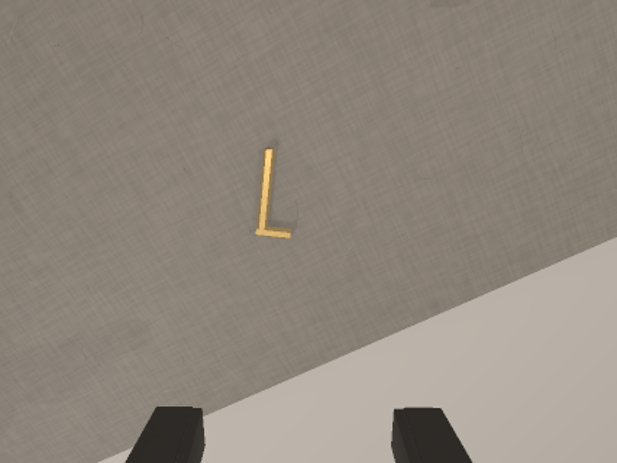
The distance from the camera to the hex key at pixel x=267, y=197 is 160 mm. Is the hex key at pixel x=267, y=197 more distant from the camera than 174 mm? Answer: No.
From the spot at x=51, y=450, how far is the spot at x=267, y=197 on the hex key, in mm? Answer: Roughly 155 mm.
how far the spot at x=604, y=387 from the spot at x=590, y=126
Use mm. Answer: Roughly 112 mm.
